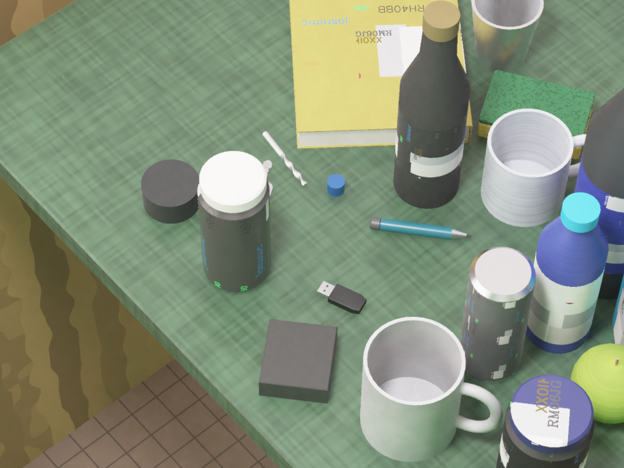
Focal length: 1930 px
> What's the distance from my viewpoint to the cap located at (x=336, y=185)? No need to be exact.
1.7m.
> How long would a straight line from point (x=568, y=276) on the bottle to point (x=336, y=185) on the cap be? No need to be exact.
0.3m.
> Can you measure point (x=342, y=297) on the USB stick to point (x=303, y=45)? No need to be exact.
0.3m.
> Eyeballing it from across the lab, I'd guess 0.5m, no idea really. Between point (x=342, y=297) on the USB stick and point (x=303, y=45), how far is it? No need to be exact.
0.3m.
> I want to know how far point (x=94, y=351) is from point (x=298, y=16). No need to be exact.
0.8m.
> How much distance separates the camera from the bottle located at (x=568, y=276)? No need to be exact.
1.6m.
